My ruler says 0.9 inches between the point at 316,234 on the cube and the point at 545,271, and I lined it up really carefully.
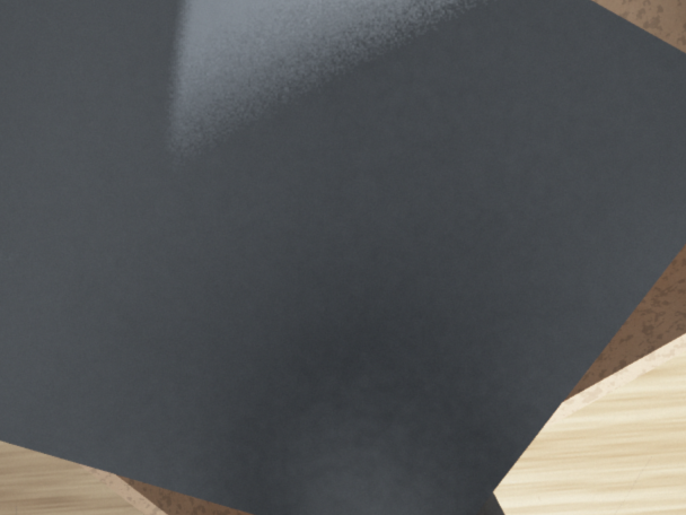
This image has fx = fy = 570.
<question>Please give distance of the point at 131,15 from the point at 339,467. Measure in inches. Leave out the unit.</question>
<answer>2</answer>
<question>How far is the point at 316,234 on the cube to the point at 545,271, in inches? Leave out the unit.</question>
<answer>0.9</answer>
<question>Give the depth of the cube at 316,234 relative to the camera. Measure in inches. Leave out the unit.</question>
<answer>2.1</answer>
